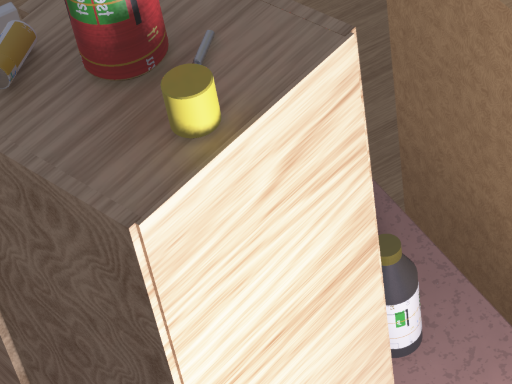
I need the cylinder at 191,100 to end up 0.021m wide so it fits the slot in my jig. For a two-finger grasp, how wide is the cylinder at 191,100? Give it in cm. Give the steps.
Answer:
Depth ~ 96.2 cm
Opposite edges: (165, 106), (217, 94)
Apparent size = sqrt((217 - 165)**2 + (106 - 94)**2) = 53 px
Focal length ~ 1410 px
True size = depth * apparent size / focal length = 96.2 * 53 / 1410 = 3.6 cm
